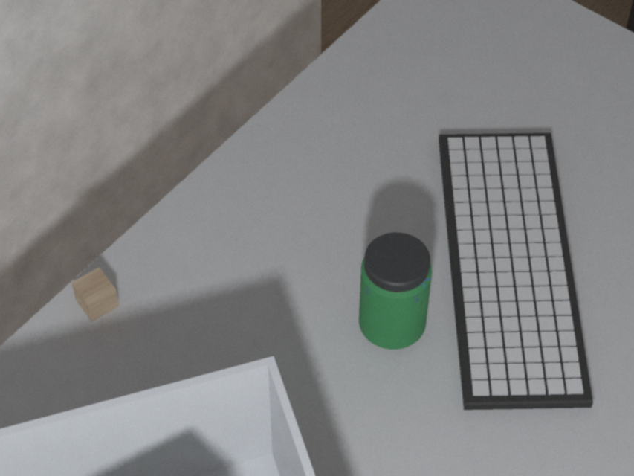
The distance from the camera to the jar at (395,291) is 1.4 metres.
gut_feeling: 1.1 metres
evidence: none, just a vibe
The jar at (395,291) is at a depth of 1.4 metres.
